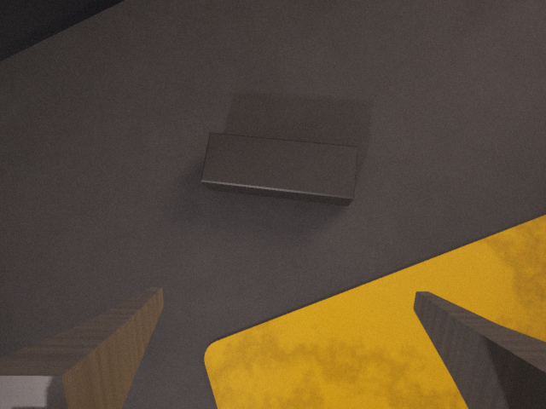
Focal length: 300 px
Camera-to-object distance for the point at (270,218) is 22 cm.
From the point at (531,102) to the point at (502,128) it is 3 cm.
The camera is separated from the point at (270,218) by 22 cm.
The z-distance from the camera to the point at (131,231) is 22.7 cm.
